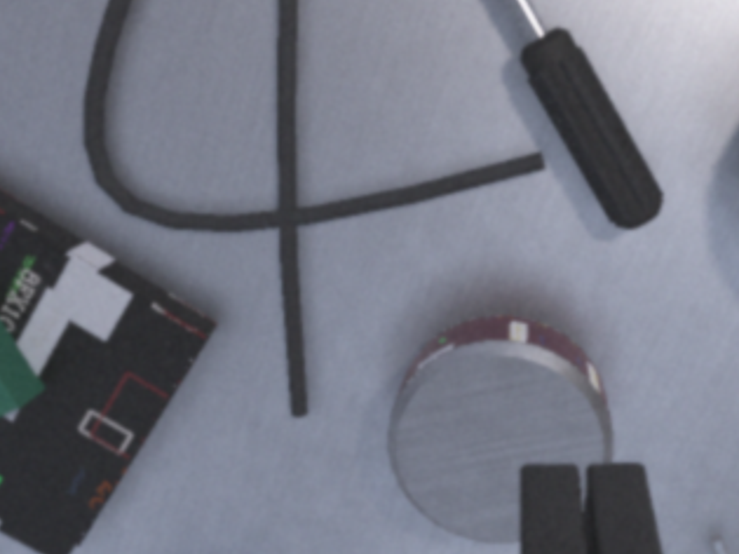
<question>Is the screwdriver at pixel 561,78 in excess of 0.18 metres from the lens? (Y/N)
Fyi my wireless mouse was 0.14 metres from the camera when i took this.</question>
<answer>Y</answer>
